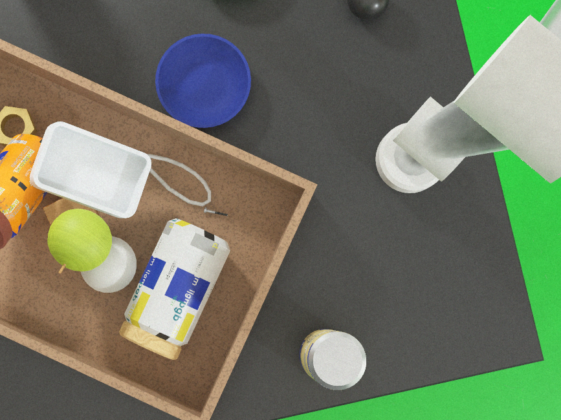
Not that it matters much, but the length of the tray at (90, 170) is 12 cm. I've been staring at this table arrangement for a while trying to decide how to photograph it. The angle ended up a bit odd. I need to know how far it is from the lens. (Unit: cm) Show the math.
Real size = 12.0 cm (as stated)
Endpoints: (38, 150), (143, 189)
Size in the image = √((143 − 38)² + (189 − 150)²) = 112 px
Focal length ≈ 1190 px
Depth = focal length × real size / size in the image = 1190 × 12.0 / 112 = 127.5 cm
